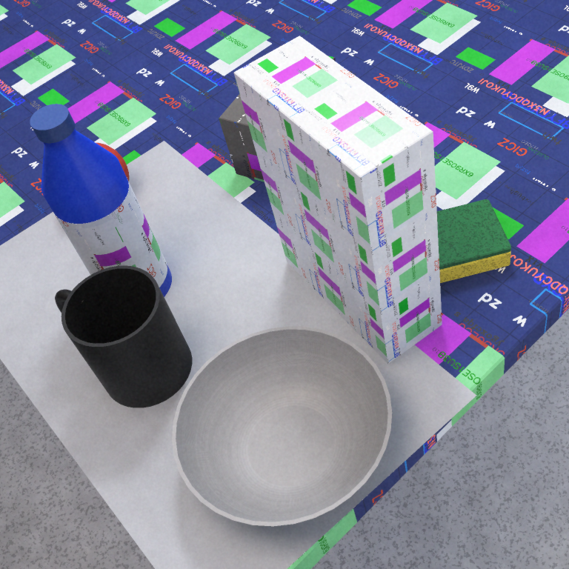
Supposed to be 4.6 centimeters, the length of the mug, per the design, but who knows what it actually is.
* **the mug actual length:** 12.1 centimeters
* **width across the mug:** 7.6 centimeters
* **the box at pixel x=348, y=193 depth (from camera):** 53.4 centimeters
